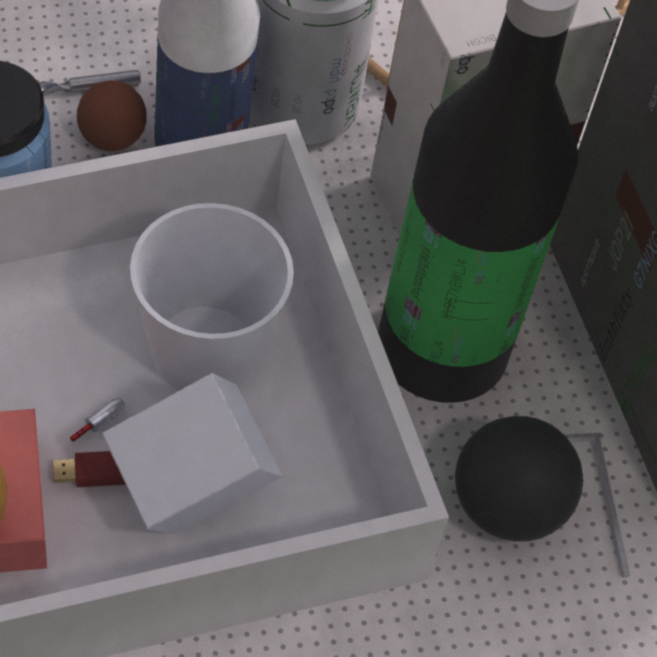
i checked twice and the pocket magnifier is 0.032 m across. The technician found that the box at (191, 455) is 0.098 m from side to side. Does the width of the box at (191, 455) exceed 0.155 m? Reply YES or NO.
NO
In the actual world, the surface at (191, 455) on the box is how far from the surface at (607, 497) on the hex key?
~0.307 m
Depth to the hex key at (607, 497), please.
~1.3 m
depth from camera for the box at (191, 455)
~1.217 m
